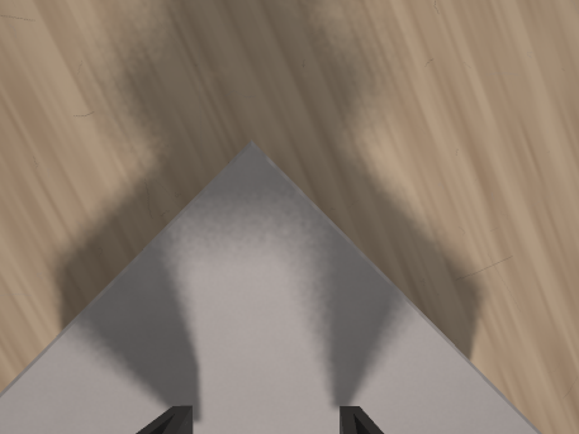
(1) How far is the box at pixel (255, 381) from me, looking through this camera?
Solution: The camera is 4 inches from the box at pixel (255, 381).
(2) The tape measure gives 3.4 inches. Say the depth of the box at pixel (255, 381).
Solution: 3.4 inches from the camera.
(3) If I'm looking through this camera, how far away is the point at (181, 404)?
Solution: Depth: 3.4 inches.
